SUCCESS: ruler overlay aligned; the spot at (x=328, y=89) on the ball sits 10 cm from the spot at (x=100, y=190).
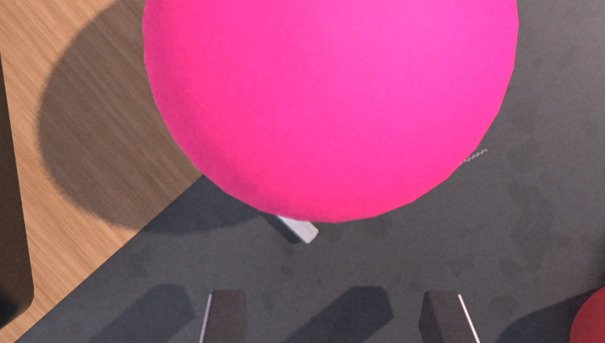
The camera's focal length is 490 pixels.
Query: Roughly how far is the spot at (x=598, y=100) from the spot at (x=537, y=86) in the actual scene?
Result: 1.5 cm.
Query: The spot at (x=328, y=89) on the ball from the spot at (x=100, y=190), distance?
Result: 10 cm.
